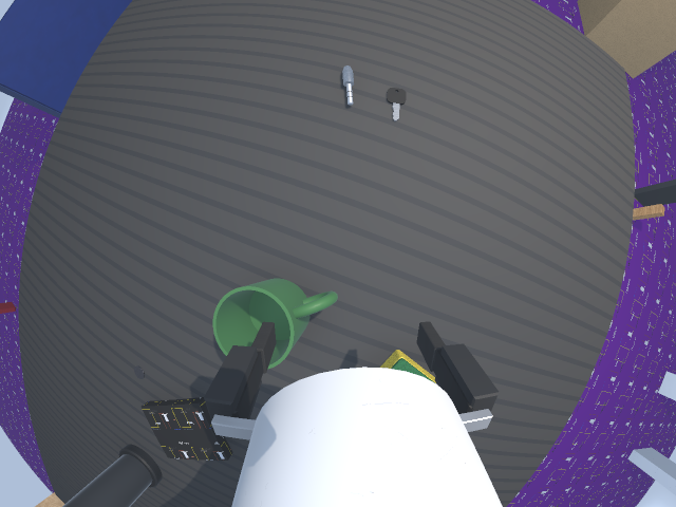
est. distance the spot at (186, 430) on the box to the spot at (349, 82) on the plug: 49.2cm
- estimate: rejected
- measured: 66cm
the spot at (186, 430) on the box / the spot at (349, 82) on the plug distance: 66cm
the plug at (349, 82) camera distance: 39.1cm
